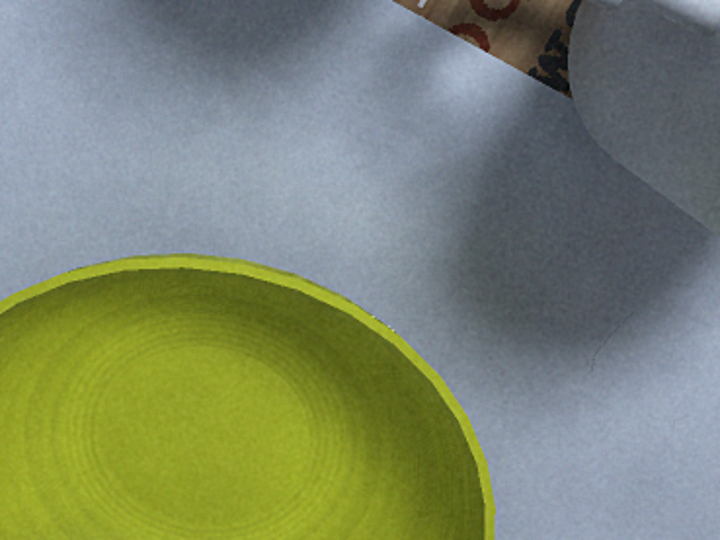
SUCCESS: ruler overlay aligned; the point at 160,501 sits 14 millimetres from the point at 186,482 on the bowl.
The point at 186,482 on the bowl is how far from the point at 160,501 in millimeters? 14 millimetres.
